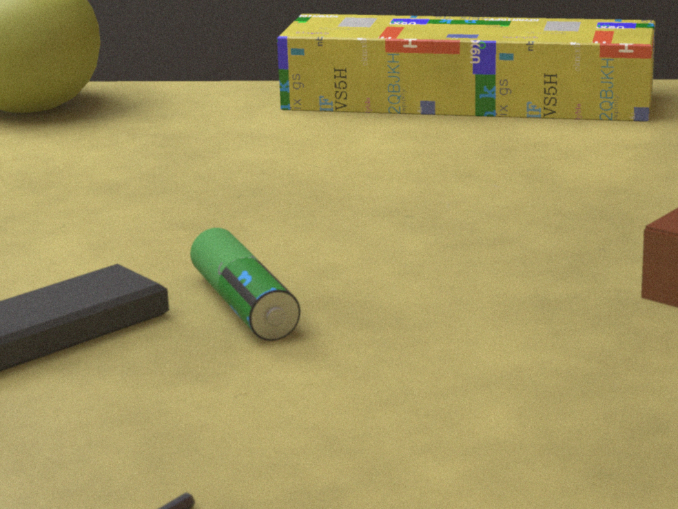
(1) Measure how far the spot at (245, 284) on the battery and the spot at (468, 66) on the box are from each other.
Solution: about 256 mm
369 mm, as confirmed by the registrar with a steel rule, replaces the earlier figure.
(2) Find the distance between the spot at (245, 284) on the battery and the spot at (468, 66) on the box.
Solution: 369 mm
